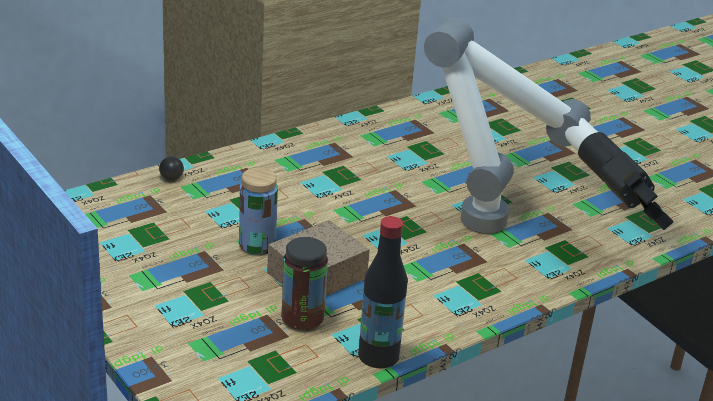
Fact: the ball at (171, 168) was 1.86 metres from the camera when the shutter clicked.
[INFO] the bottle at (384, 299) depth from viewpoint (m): 1.48
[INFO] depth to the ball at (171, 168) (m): 1.86
